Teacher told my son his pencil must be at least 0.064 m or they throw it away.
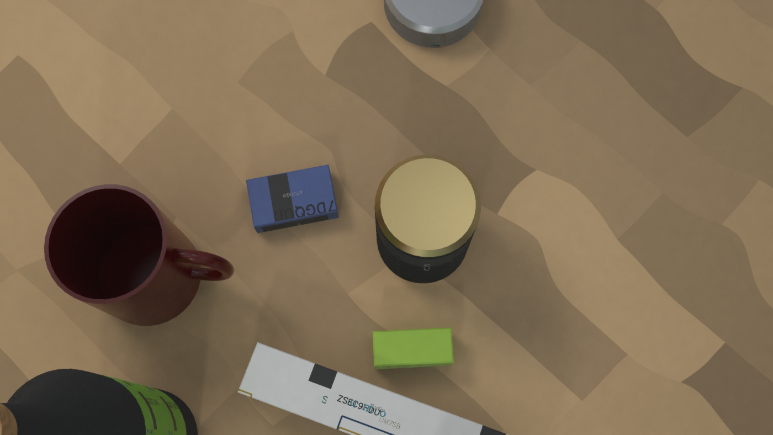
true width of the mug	0.08 m
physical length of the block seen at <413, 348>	0.06 m
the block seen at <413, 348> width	0.03 m
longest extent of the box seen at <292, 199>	0.07 m
